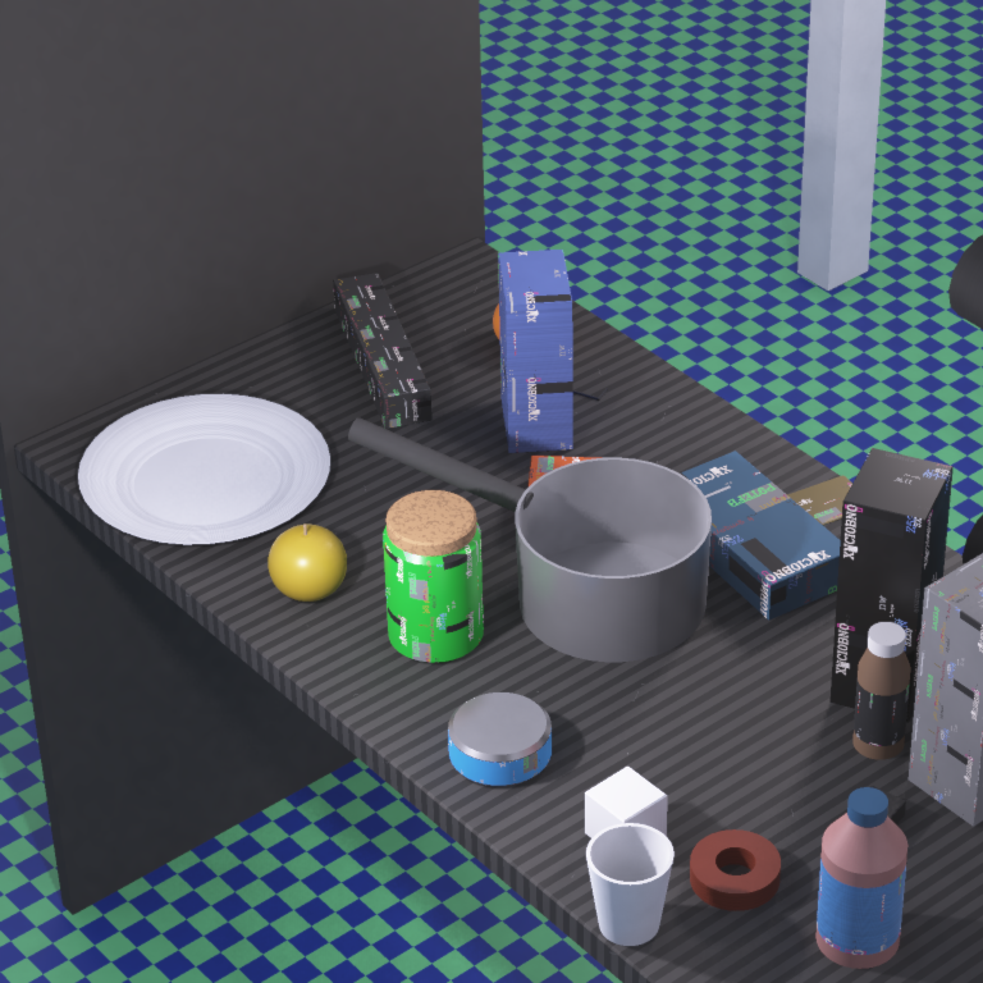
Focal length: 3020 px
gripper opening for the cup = 0.06 metres
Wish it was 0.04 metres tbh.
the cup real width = 0.06 metres
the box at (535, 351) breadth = 0.06 metres
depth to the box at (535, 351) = 2.77 metres
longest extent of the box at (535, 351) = 0.19 metres
